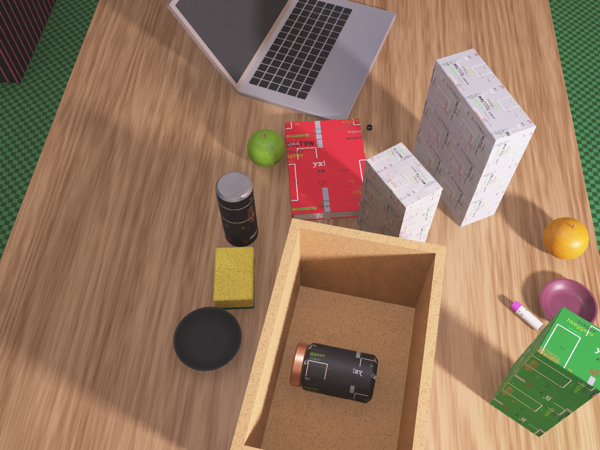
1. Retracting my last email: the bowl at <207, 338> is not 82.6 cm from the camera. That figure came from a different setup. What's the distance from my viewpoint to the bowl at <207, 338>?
89.4 cm.
